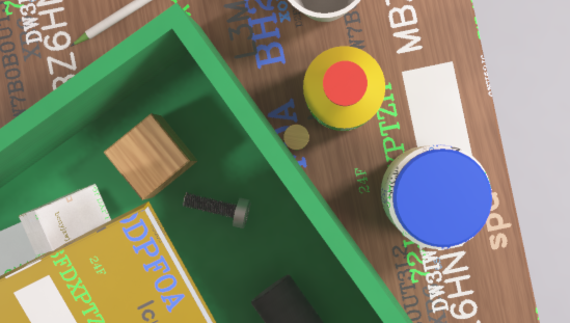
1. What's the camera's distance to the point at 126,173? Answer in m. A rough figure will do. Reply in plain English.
0.72 m, roughly.
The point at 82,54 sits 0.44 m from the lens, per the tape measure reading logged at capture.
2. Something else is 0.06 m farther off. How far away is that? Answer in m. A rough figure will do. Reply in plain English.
That would be 0.5 m.
